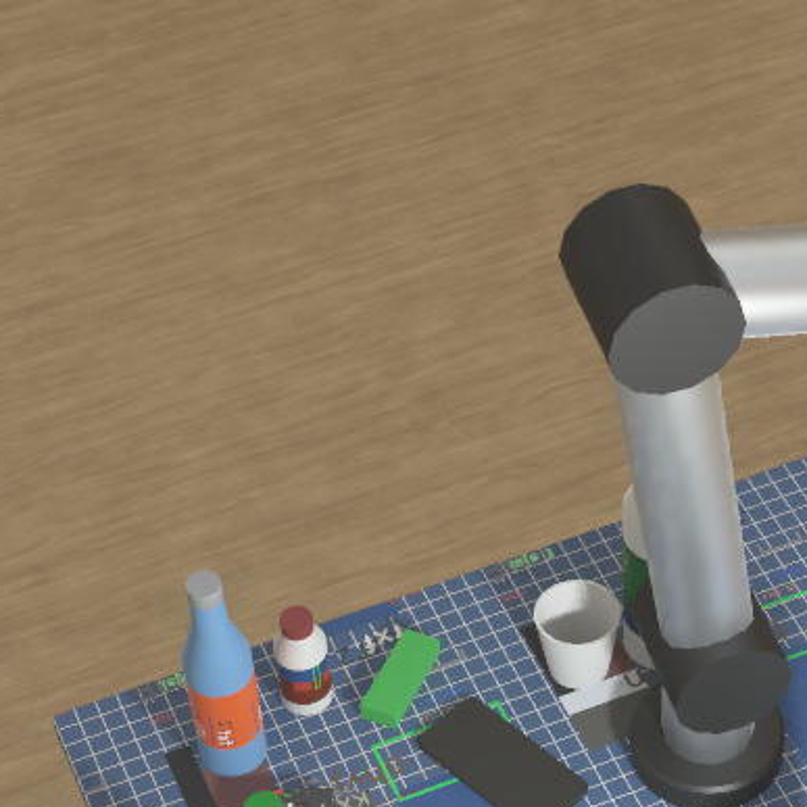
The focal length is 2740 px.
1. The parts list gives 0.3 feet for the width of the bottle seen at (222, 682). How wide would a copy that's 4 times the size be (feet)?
1.2
